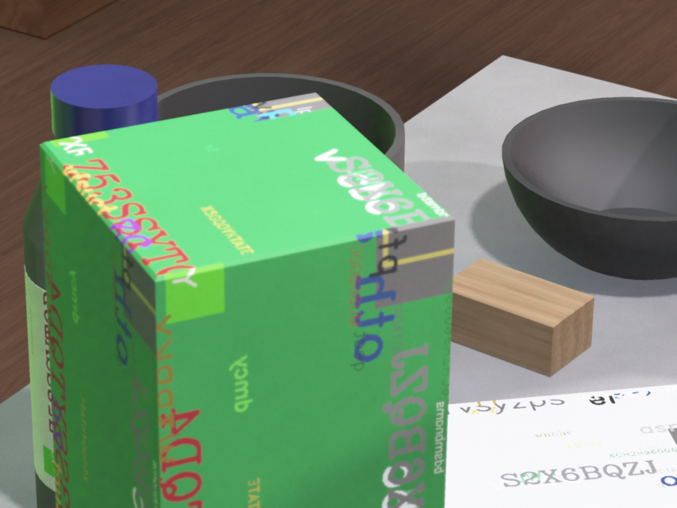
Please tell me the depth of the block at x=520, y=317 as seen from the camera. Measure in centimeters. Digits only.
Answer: 88
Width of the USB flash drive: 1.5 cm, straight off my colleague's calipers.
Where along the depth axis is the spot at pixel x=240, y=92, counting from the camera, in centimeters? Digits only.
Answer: 91
